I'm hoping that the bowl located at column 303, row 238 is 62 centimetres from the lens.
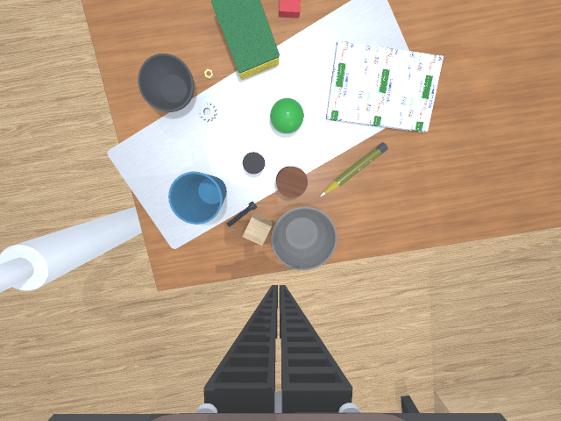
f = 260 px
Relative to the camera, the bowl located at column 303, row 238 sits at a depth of 50.1 centimetres.
